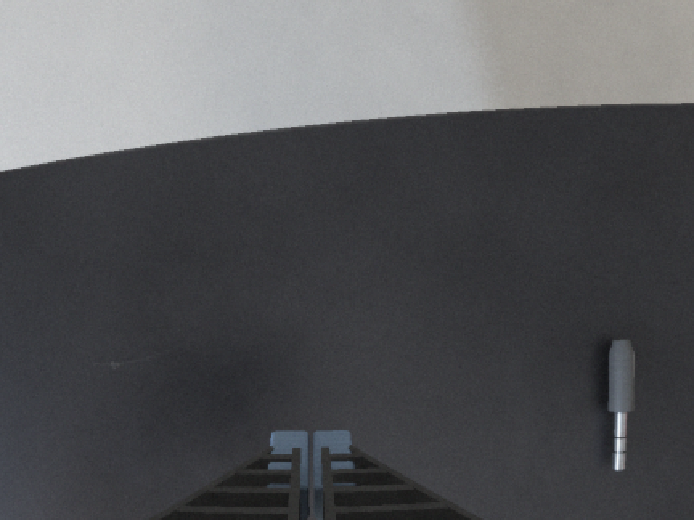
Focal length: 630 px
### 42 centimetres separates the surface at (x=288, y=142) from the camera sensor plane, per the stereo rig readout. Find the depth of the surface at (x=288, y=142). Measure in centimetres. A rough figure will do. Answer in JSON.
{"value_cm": 42}

